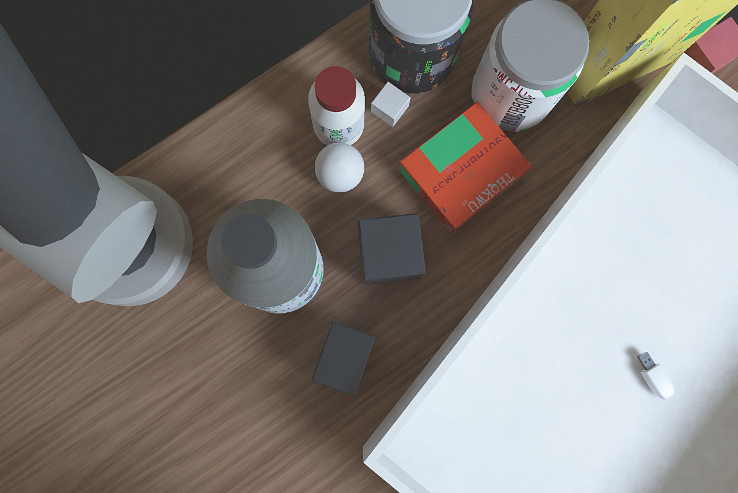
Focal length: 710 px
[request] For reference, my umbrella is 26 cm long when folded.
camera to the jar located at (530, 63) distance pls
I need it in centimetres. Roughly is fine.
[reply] approximately 49 cm
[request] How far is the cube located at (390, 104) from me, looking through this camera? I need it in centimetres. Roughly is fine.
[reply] approximately 57 cm
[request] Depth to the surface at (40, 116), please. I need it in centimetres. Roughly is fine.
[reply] approximately 31 cm
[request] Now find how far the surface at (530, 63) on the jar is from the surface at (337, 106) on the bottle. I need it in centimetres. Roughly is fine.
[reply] approximately 14 cm
